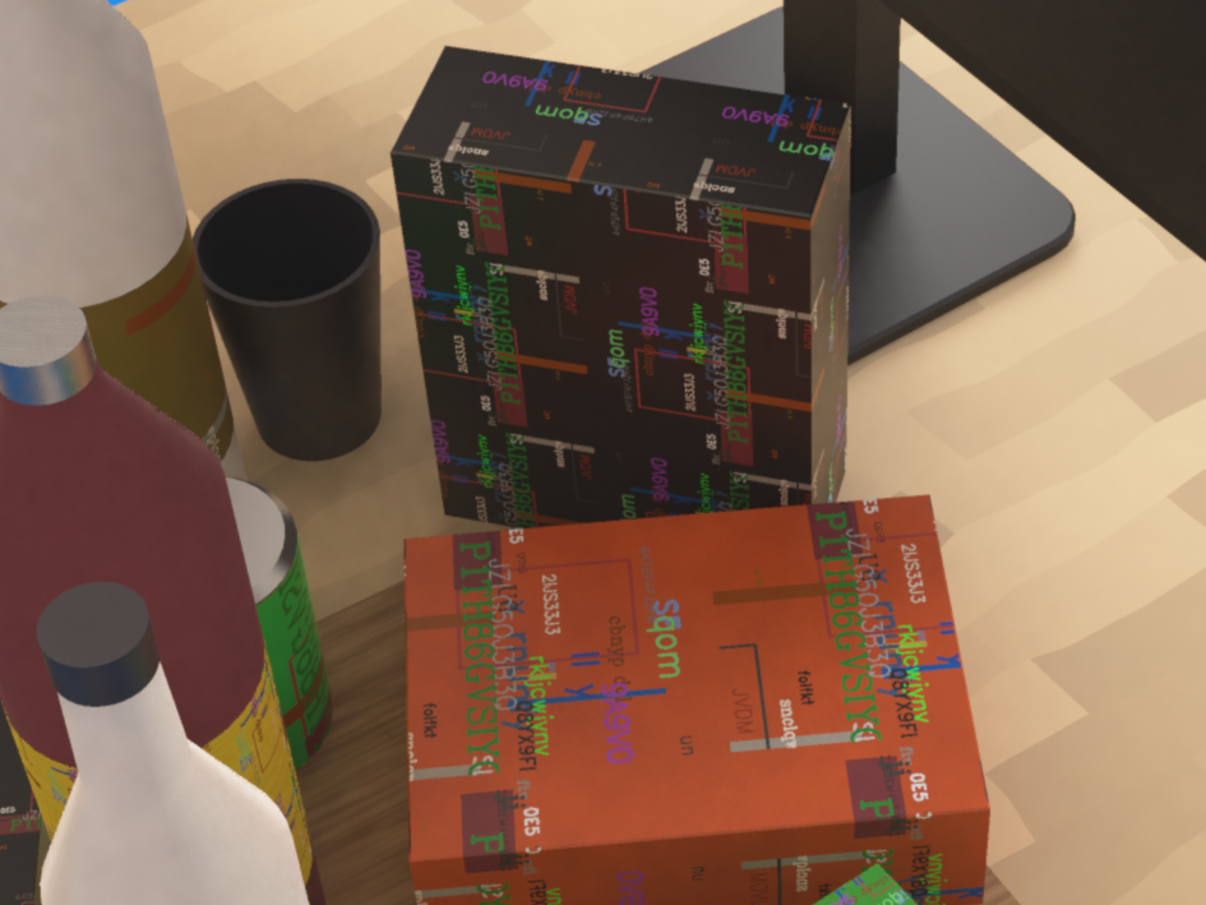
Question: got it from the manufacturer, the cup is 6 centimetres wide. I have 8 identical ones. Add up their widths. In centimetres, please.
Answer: 48 centimetres

